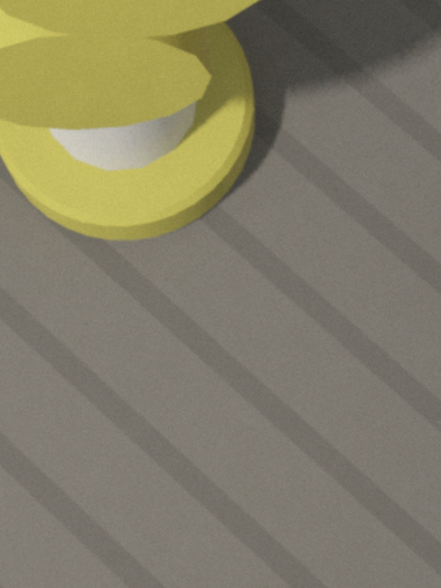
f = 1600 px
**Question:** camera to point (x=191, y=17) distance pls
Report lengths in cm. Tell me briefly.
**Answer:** The z-distance from the camera to point (x=191, y=17) is 63 centimetres.

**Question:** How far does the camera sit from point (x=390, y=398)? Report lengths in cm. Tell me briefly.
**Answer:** The camera is separated from point (x=390, y=398) by 85 centimetres.

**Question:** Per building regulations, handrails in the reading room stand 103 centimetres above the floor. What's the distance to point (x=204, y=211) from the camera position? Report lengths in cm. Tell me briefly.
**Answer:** Point (x=204, y=211) sits 88 centimetres from the camera.

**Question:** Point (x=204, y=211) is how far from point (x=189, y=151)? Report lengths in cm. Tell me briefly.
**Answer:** Straight-line distance, point (x=189, y=151) to point (x=204, y=211): 4 centimetres.

